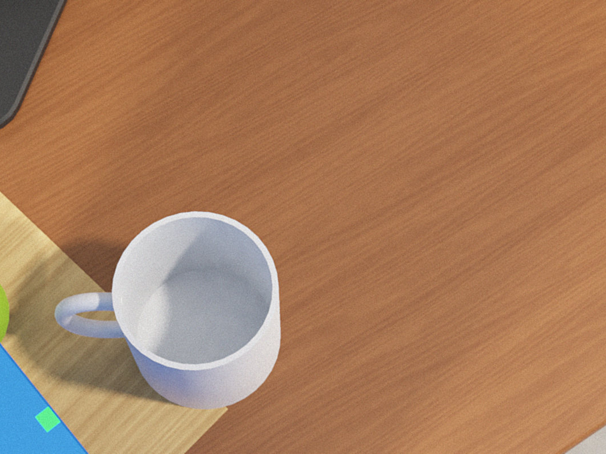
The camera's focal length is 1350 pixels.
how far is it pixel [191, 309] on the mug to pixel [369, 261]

About 111 mm apart.

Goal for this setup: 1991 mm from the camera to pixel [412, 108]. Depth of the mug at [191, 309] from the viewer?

It's about 802 mm away.

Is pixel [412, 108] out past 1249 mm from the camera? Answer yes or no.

No.

